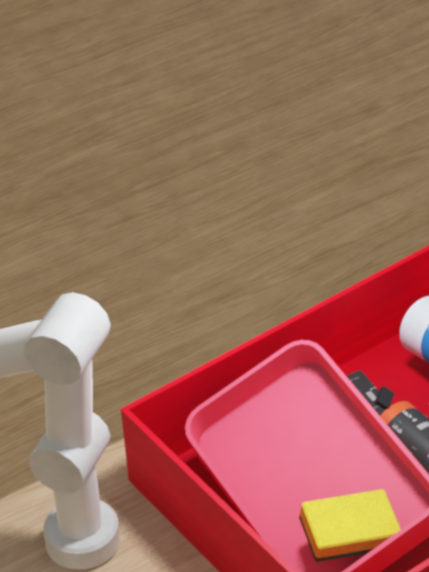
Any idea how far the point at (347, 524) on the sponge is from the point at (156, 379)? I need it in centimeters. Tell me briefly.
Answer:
~133 cm
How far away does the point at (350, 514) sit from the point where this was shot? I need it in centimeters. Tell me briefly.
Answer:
189 cm from the camera.
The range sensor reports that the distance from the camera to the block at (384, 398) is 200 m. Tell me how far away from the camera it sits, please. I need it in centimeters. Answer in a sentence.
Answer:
200 m can't be right. It looks like about 204 cm.
